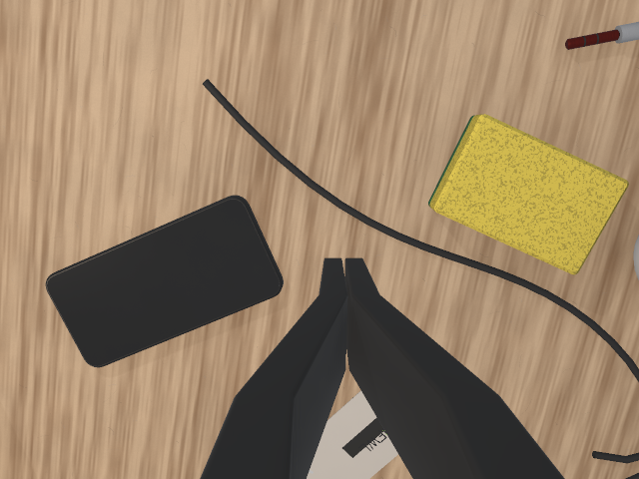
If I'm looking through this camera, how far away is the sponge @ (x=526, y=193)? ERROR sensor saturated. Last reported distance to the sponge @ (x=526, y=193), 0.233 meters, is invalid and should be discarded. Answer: 0.315 meters.
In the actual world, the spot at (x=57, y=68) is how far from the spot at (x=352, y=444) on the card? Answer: 0.323 meters.
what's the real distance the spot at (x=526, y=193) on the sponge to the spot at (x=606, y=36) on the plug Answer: 0.103 meters.
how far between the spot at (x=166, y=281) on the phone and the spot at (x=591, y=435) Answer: 0.314 meters.
